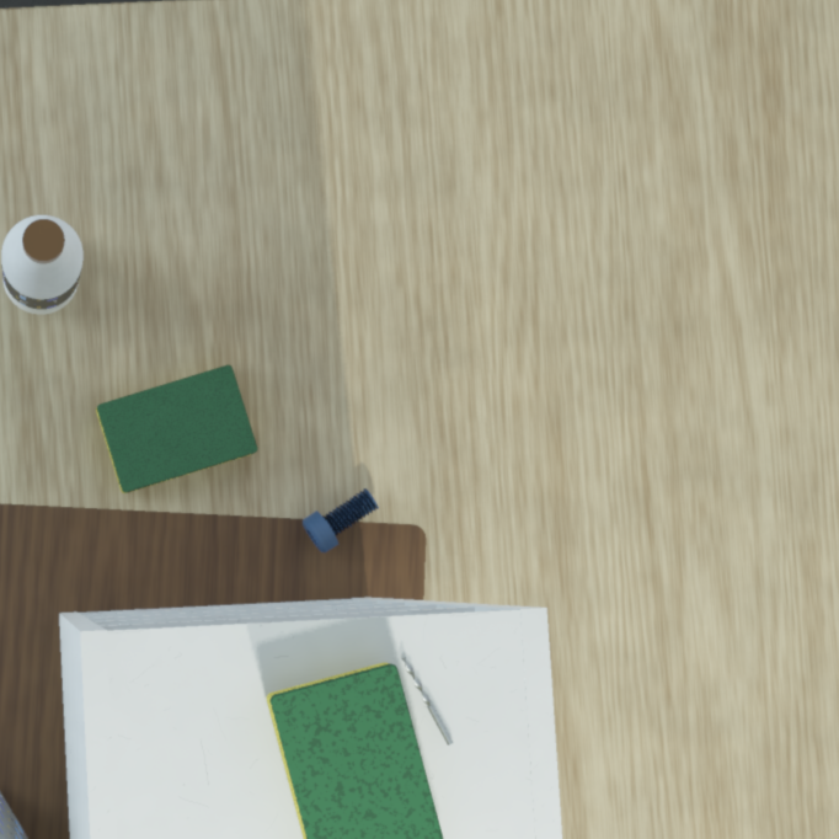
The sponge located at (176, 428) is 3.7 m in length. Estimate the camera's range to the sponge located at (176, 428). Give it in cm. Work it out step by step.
3.7 m can't be right, so I'll go by the picture.
True span ≈ 10.9 cm
Endpoints: (109, 449), (244, 408)
Apparent span = sqrt((244 - 109)^2 + (449 - 408)^2) = 141 px
Focal length ≈ 2690 px
Depth = focal length * true span / apparent span = 2690 * 10.9 / 141 = 208.0 cm
